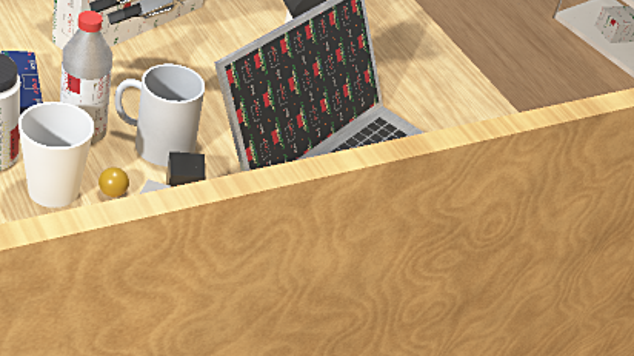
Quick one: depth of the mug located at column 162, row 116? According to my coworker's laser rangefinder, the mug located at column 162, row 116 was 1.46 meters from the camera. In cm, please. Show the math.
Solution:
Distance ≈ 146.0 cm (as stated)
There's nothing to calculate: the depth is 146.0 cm.
